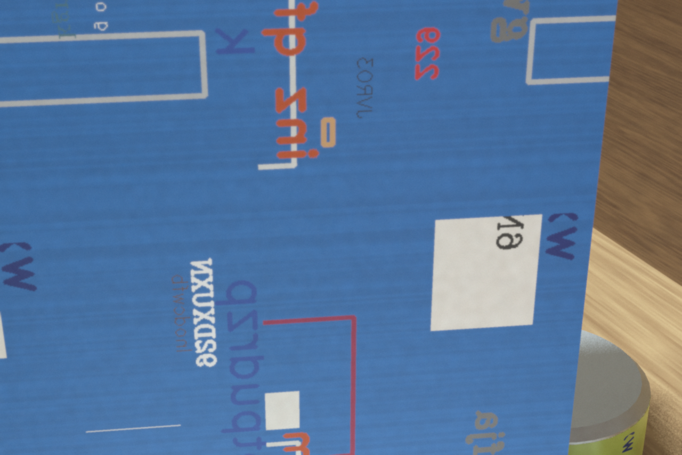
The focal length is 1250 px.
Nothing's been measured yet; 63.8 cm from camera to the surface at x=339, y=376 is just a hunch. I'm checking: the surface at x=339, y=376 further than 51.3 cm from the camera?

no

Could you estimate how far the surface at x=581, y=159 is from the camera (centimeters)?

36.3 cm

